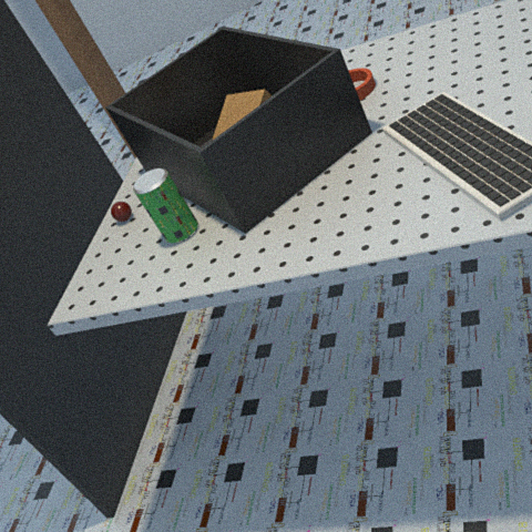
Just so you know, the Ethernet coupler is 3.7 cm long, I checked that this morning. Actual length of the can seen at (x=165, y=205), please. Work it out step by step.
Depth ≈ 129.3 cm
Edges: (145, 173), (188, 239)
Size in the image = √((188 - 145)² + (239 - 173)²) = 79 px
Focal length ≈ 750 px
Physical size = depth · size in the image / focal length = 129.3 · 79 / 750 = 13.6 cm
